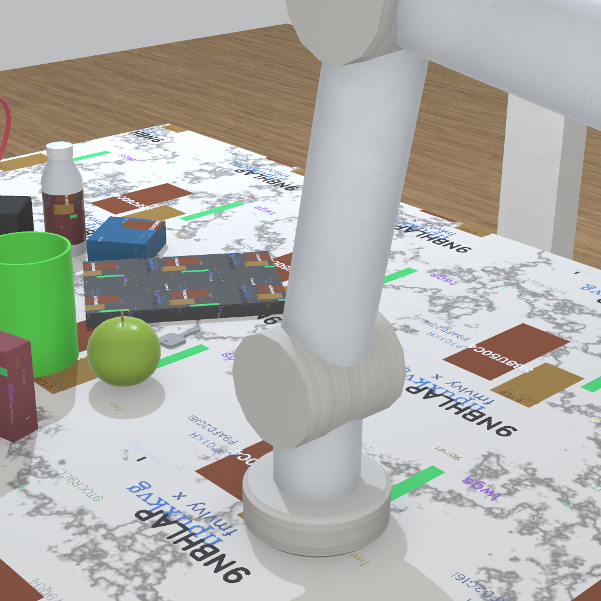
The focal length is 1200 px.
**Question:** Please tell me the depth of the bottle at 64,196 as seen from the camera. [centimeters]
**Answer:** 138.6 centimetres.

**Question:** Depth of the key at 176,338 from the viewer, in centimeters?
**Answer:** 121.1 centimetres.

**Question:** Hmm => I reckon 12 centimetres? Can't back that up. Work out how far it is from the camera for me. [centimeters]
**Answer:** 121.1 centimetres.

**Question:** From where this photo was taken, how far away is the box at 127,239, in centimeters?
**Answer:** 139 centimetres.

